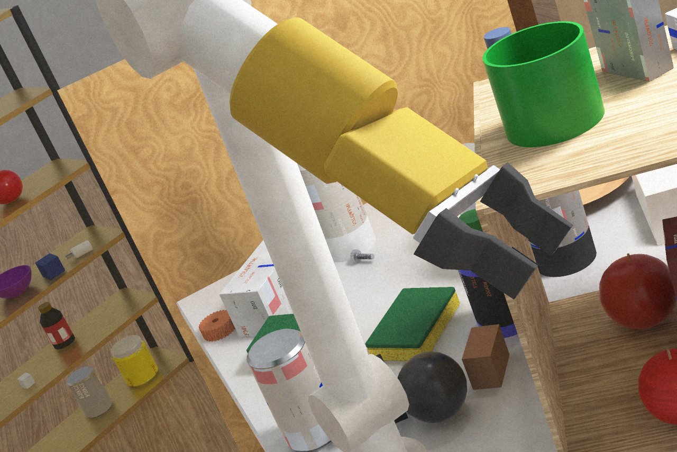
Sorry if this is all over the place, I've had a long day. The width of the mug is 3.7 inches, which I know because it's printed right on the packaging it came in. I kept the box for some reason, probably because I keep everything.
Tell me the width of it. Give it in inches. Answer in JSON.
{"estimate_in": 3.7}
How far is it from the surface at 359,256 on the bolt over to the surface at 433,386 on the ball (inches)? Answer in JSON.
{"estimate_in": 18.1}
